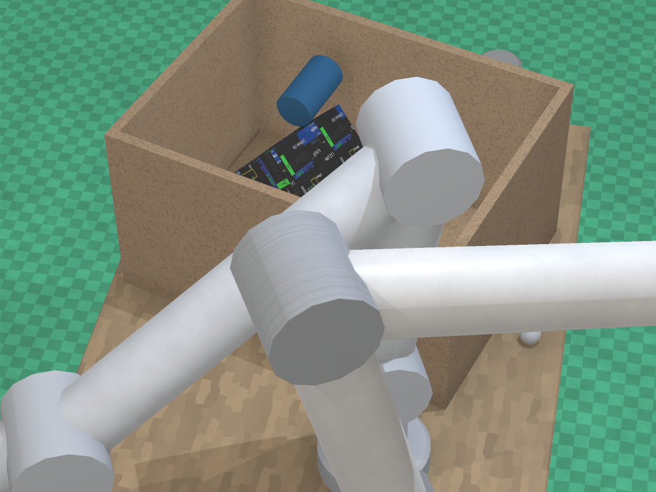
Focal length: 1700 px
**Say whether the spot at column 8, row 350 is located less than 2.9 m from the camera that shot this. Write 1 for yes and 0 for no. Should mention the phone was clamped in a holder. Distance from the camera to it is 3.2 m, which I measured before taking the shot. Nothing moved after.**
0

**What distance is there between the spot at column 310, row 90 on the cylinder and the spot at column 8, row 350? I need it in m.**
1.26 m

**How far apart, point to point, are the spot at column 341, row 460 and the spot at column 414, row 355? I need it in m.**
0.29 m

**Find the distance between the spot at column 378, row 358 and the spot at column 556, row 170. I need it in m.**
0.46 m

